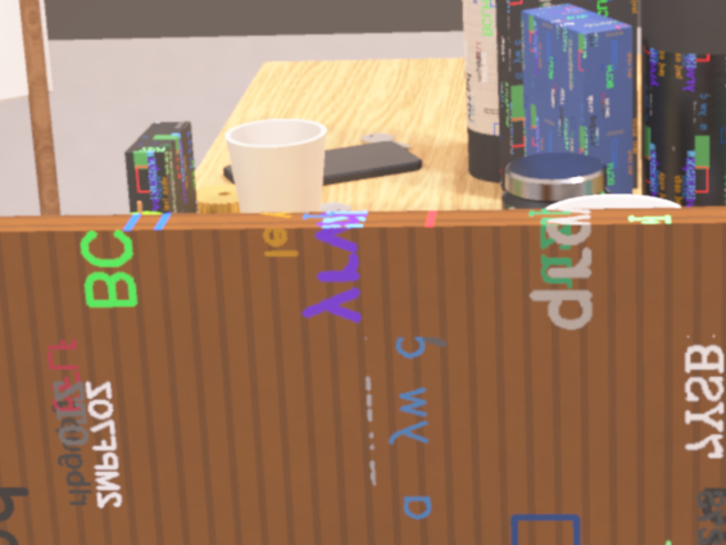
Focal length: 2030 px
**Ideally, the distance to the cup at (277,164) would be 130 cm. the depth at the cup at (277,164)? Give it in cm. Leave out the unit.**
143.2

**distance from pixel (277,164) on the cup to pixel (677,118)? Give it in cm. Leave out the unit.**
28.2

